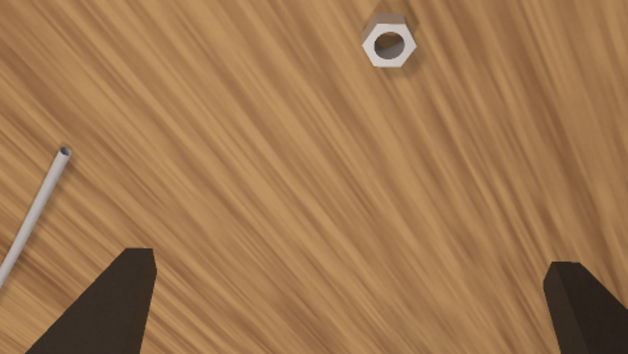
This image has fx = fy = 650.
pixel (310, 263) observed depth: 307 mm
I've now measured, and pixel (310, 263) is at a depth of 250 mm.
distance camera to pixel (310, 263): 250 mm
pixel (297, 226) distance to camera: 238 mm
